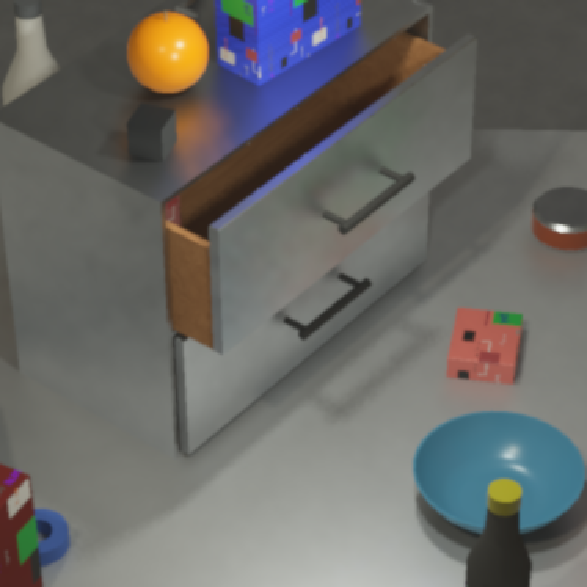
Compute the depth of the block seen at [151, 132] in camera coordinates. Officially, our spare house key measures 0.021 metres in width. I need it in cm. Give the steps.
Actual span ≈ 4.7 cm
Edge pixels: (127, 132), (176, 132)
Apparent span = 176 − 127 = 49 px
Focal length ≈ 2310 px
Distance from the camera = focal length × actual span ÷ apparent span = 2310 × 4.7 ÷ 49 = 221.6 cm
